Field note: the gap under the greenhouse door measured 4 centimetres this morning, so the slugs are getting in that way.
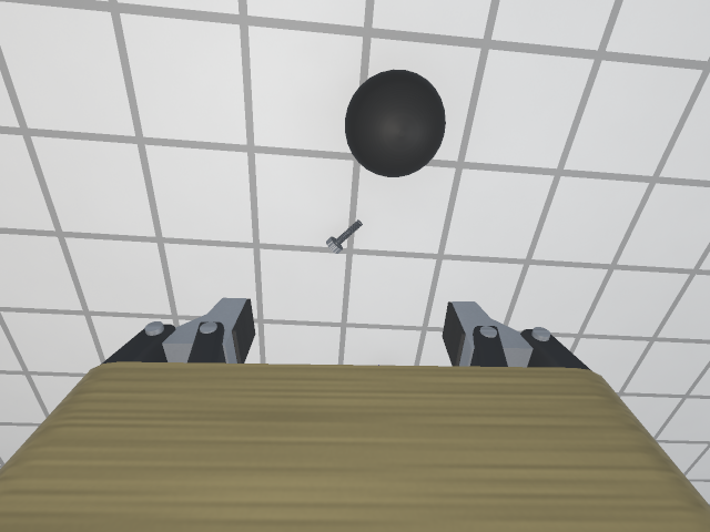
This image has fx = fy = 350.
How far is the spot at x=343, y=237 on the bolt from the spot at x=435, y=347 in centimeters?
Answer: Close to 10 centimetres.
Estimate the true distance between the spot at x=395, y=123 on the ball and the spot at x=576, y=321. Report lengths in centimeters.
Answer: Approximately 19 centimetres.
